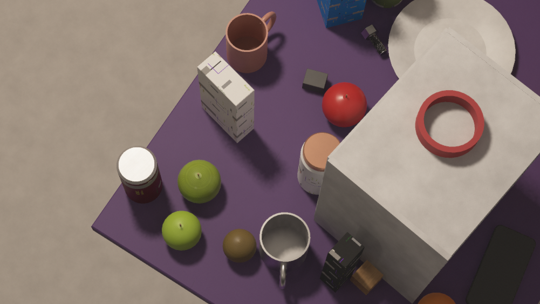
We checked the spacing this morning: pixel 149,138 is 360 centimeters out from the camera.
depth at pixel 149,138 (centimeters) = 360
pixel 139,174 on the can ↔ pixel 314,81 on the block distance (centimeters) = 48
